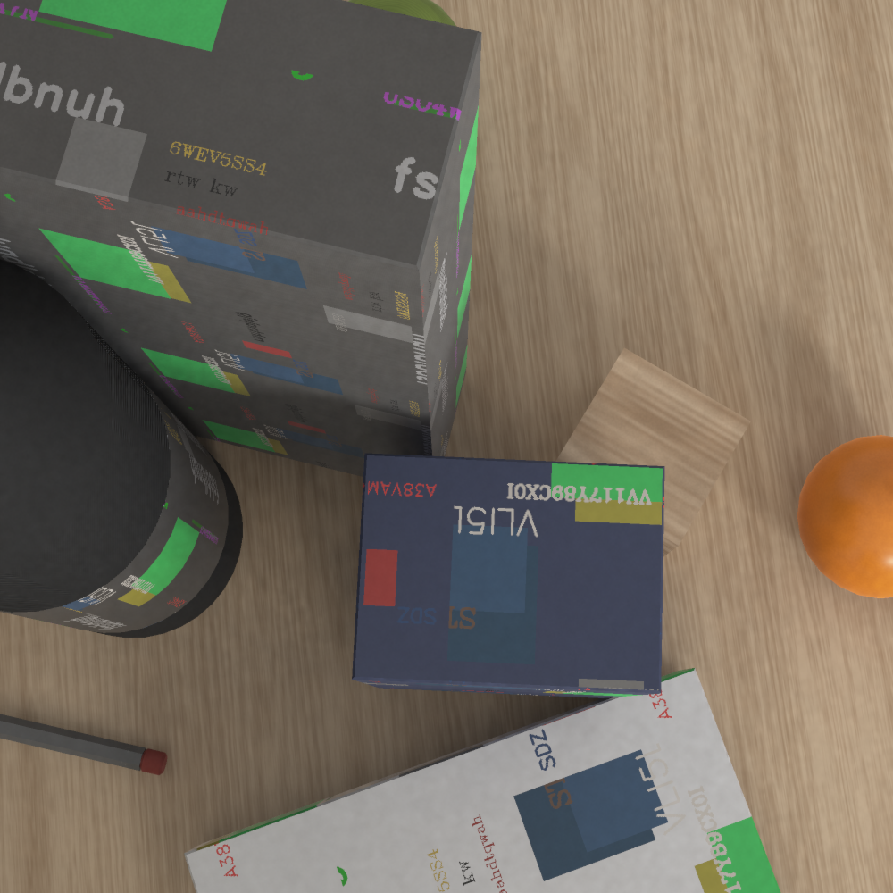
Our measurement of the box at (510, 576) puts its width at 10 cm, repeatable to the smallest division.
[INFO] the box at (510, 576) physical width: 10 cm
